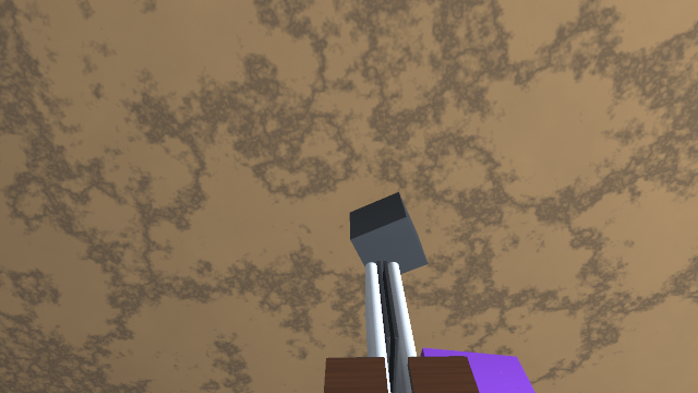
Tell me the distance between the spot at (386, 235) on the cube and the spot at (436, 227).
About 0.059 m, straight-line.
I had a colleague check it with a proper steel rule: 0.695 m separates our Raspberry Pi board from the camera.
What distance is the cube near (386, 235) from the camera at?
Roughly 0.239 m from the viewpoint.
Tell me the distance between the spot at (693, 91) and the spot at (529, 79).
Approximately 0.107 m.
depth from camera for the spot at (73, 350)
Close to 0.329 m.
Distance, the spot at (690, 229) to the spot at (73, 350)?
It's about 0.511 m.
